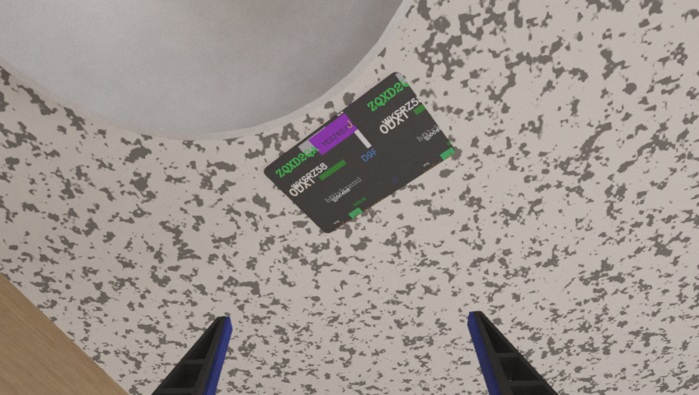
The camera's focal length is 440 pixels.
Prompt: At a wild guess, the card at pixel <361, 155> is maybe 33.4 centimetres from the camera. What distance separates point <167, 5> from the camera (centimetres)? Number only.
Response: 18

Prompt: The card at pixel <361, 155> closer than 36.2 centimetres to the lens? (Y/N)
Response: Y

